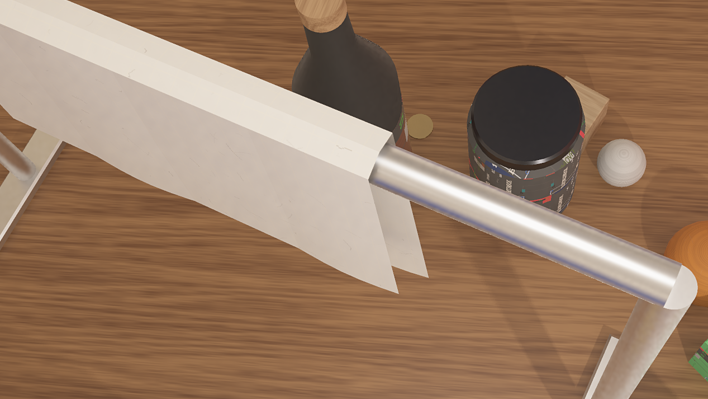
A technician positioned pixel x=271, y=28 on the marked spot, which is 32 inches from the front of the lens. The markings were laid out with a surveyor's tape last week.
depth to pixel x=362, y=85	22.9 inches
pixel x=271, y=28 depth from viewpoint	32 inches
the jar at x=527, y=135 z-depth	24.8 inches
